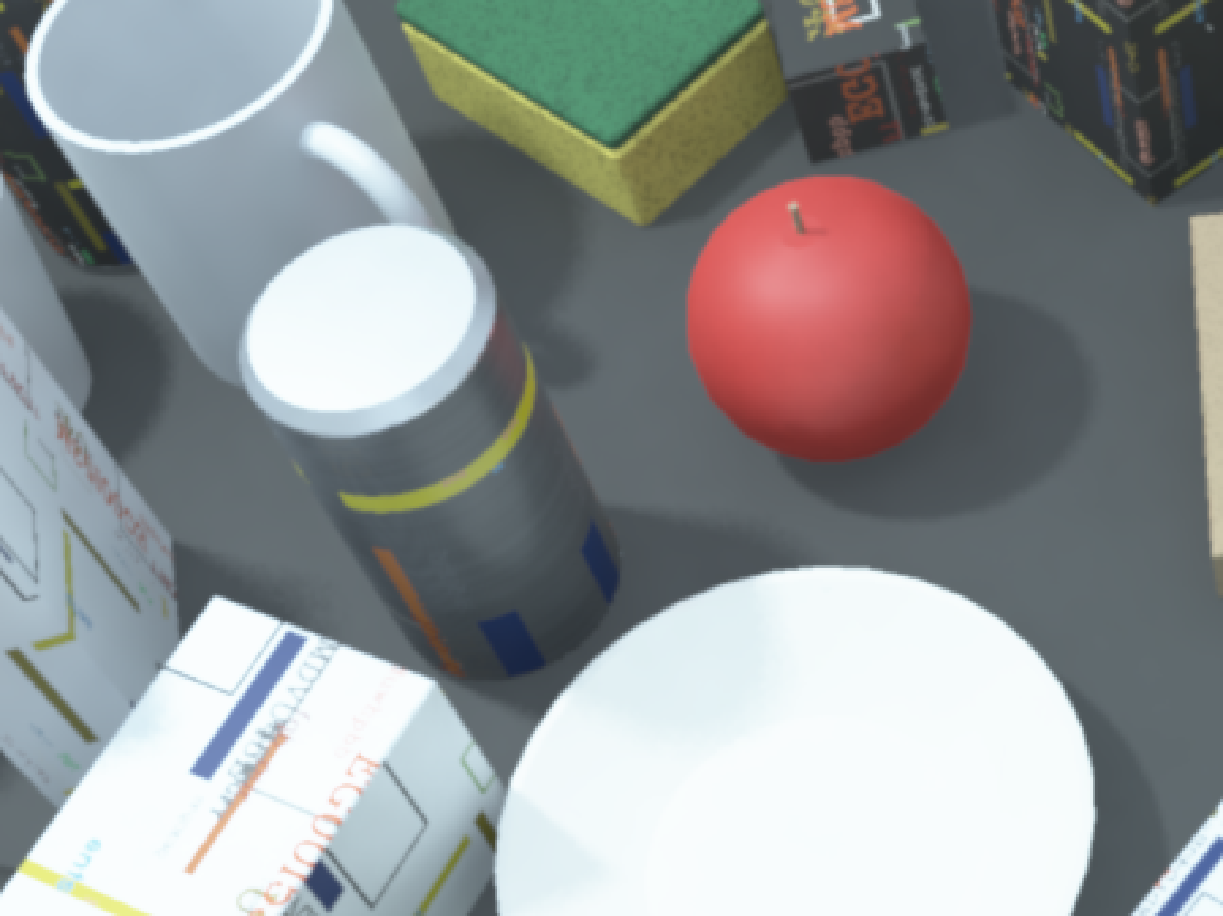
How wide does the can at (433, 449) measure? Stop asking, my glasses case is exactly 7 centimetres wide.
Around 6.3 centimetres, I'd say.
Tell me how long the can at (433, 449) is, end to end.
Looks like 13.1 centimetres.
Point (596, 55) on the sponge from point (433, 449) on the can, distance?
Straight line: 20.6 centimetres.
